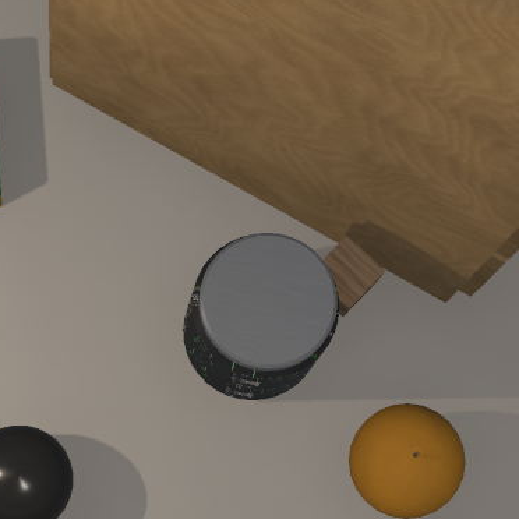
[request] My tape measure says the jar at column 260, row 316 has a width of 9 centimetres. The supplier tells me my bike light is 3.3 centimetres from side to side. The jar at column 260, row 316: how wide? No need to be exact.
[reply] 9 centimetres
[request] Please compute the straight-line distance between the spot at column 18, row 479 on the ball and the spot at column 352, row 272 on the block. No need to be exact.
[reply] 26 centimetres
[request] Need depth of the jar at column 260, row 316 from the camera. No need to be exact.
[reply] 139 centimetres
